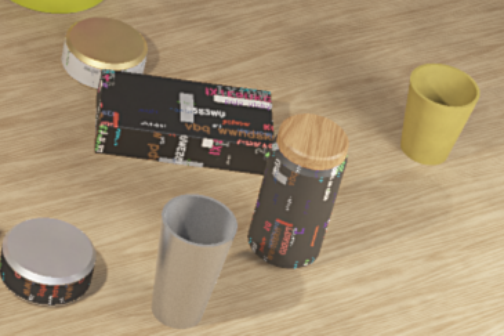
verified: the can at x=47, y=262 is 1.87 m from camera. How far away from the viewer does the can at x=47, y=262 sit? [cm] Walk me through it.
Depth = 187.0 cm (given)
No estimate is needed, so the answer is 187.0 cm.
